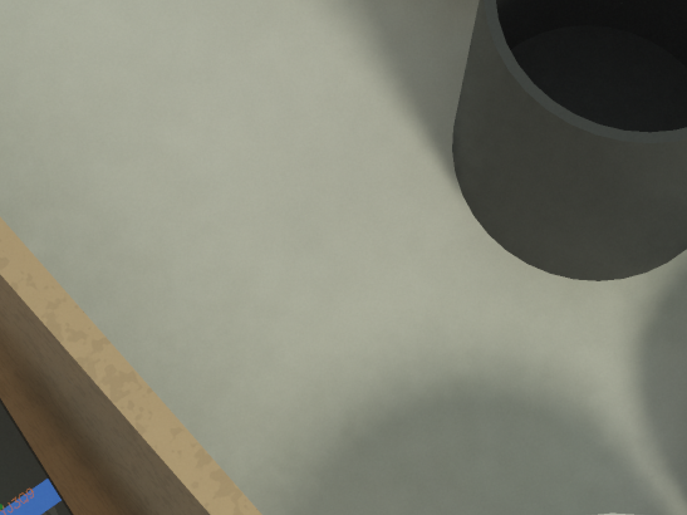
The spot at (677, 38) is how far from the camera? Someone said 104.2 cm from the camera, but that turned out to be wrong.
~84.4 cm

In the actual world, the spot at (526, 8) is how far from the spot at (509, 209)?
~6.1 cm

